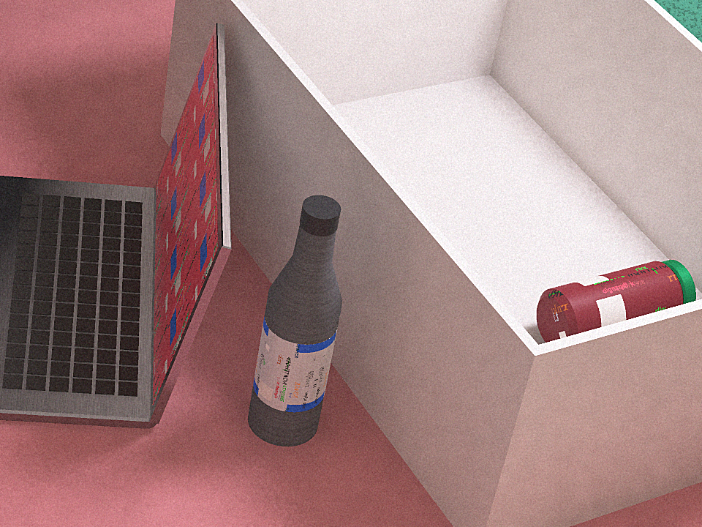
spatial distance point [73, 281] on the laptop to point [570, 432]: 0.48 meters
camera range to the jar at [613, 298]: 1.72 meters
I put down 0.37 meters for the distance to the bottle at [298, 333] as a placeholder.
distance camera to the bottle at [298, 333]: 1.52 meters
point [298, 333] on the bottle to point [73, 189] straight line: 0.38 meters
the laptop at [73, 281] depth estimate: 1.7 meters
